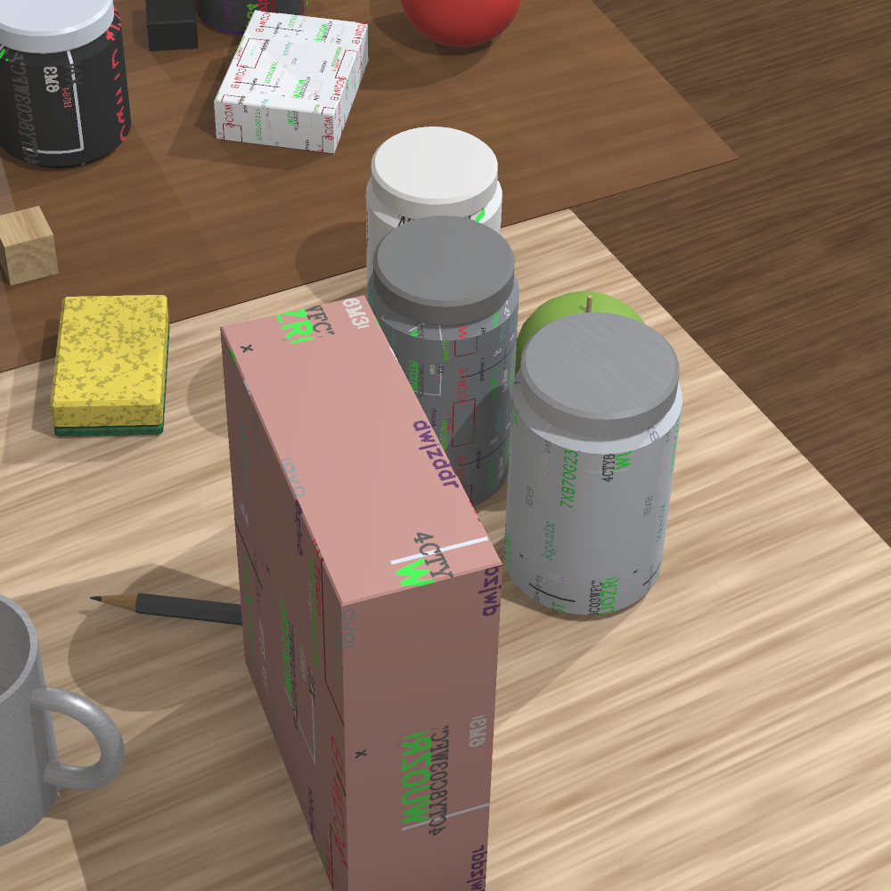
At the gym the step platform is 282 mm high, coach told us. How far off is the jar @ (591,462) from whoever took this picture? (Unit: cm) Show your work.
Physical span ≈ 7.4 cm
Edge pixels: (509, 458), (673, 468)
Span in the image = sqrt((673 - 509)^2 + (468 - 458)^2) = 164 px
Focal length ≈ 2140 px
Distance from the camera = focal length * physical span / span in the image = 2140 * 7.4 / 164 = 96.6 cm
